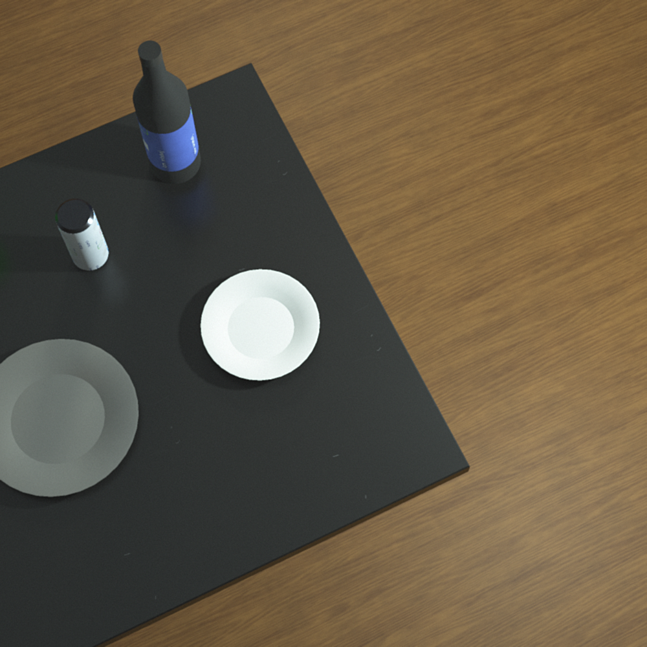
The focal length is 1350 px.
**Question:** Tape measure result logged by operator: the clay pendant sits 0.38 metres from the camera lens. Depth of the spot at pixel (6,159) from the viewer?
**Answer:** 2.8 metres

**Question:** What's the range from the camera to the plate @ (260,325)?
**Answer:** 1.92 metres

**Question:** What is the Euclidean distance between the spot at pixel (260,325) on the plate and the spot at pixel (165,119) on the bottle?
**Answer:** 0.32 metres

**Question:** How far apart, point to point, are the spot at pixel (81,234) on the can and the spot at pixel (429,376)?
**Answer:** 0.96 metres

